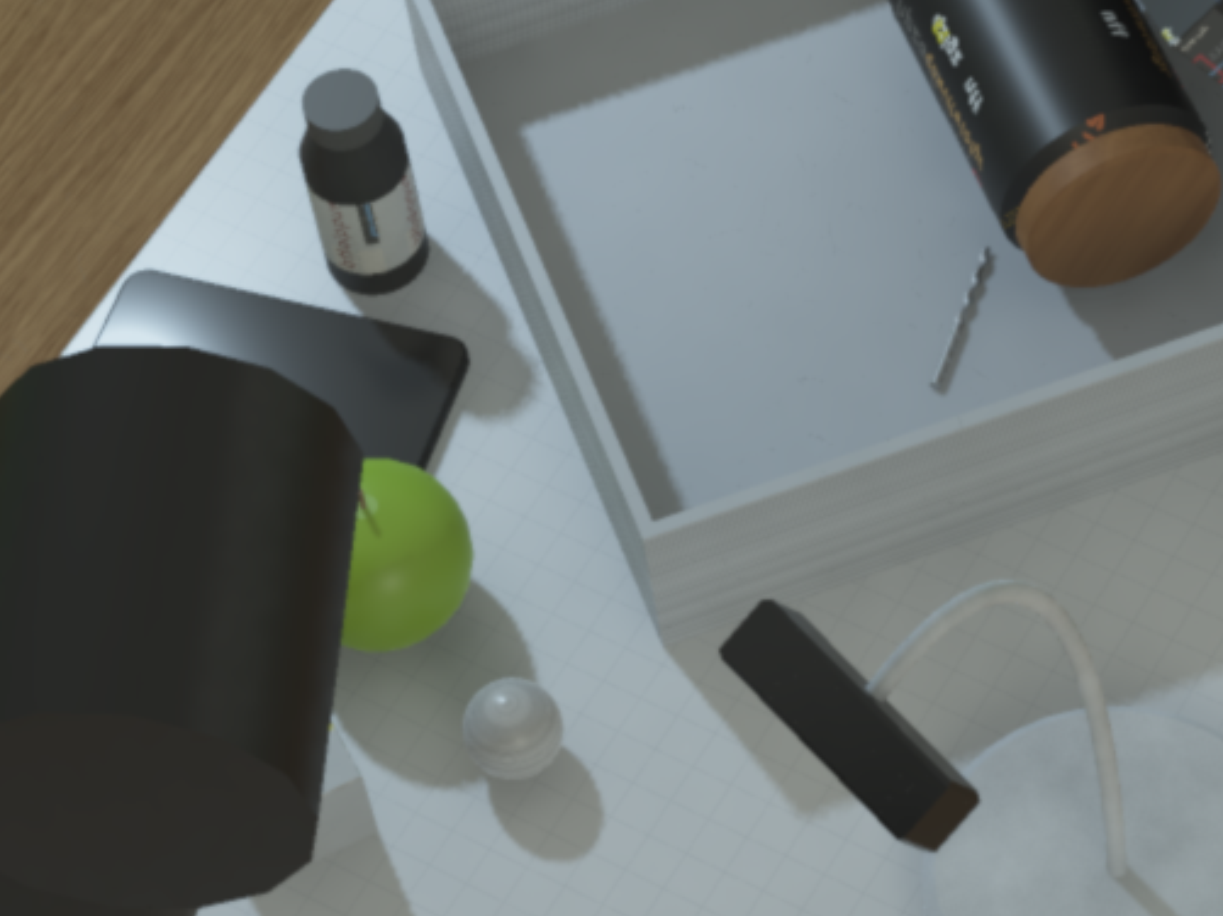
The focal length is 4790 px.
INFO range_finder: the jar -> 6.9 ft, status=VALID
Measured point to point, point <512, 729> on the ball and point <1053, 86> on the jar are 1.2 ft apart.
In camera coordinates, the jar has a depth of 6.9 ft.
